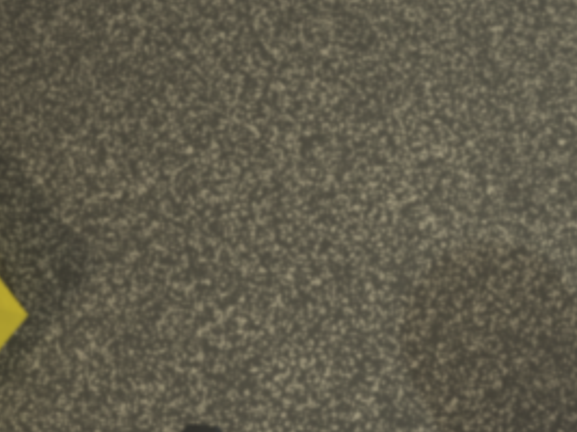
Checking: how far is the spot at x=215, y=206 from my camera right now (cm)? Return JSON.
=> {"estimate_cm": 33}
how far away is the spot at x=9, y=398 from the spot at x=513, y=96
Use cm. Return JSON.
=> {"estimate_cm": 33}
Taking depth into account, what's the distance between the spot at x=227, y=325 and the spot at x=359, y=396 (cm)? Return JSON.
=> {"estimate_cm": 8}
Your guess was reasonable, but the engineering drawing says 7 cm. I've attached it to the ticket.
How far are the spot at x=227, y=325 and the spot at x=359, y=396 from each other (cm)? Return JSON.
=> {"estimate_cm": 7}
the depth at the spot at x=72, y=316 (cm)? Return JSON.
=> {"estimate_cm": 29}
